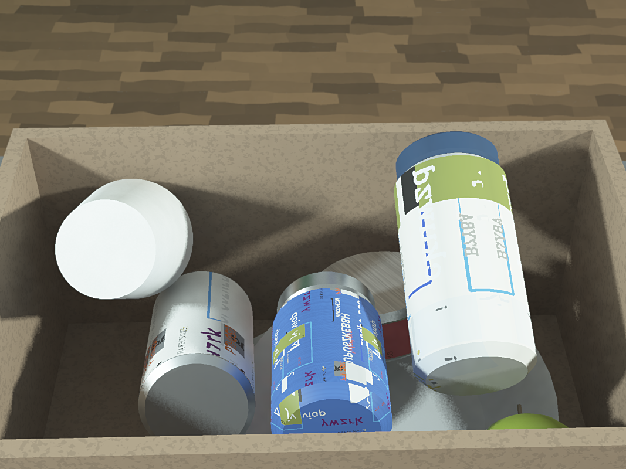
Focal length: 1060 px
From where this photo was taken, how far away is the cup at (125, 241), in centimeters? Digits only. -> 58.1
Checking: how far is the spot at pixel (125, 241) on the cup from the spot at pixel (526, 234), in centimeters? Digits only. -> 29.2
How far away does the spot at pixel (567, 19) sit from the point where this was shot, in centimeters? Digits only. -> 292.7
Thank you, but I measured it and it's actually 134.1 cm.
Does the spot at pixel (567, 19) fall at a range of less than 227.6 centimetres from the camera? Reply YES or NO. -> YES
